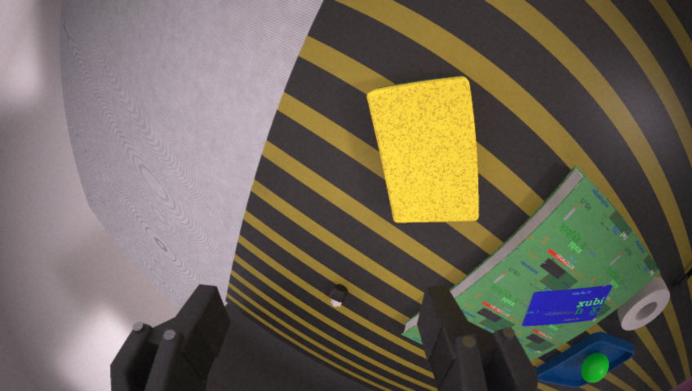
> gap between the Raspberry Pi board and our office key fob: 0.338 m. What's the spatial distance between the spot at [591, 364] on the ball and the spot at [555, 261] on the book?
0.226 m
